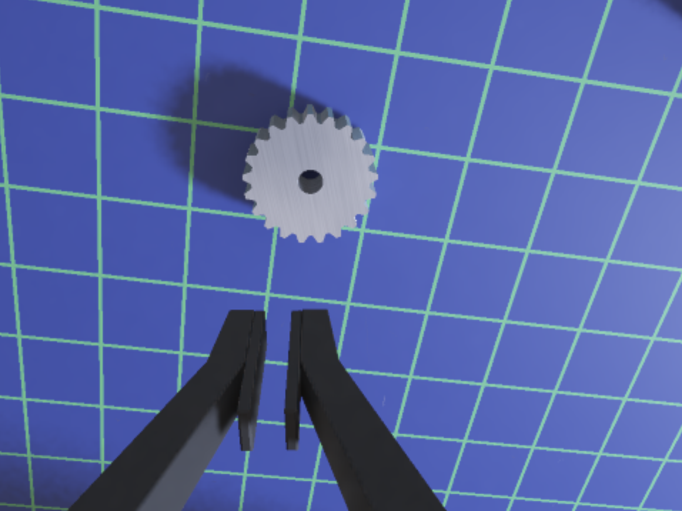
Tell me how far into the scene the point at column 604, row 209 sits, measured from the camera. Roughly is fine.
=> 21 centimetres.
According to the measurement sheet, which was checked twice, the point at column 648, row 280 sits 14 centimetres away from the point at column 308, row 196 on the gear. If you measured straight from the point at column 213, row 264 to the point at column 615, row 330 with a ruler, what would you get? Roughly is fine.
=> 16 centimetres.
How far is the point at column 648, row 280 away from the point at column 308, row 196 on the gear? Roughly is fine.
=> 14 centimetres.
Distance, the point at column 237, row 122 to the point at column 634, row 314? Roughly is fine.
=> 17 centimetres.
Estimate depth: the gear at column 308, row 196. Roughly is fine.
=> 19 centimetres.
